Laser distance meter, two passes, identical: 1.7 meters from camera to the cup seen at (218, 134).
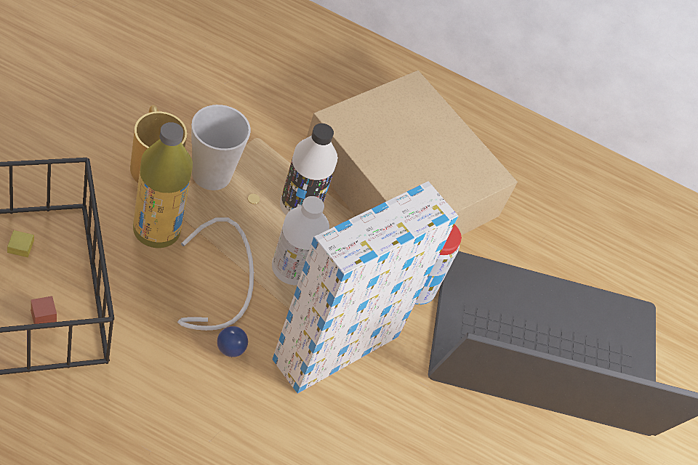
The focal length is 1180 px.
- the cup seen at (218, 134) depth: 1.7 meters
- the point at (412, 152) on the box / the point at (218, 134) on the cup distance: 0.3 meters
